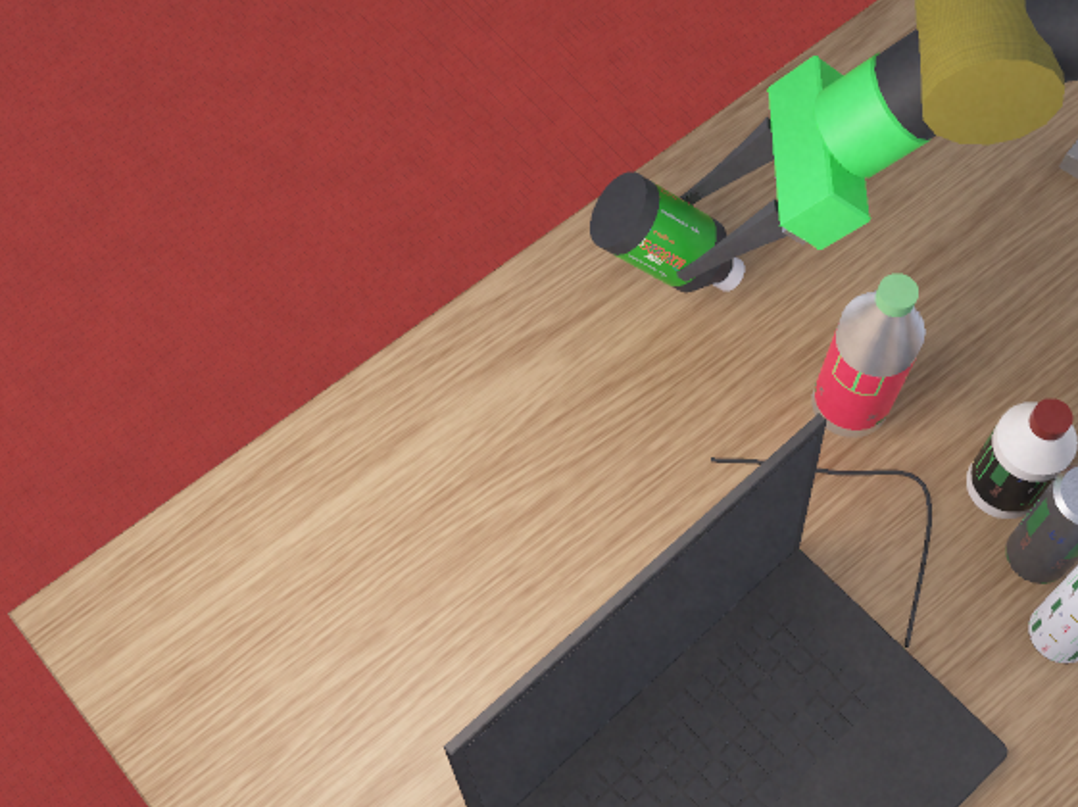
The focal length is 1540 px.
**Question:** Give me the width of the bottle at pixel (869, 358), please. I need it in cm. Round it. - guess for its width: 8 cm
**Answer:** 6 cm

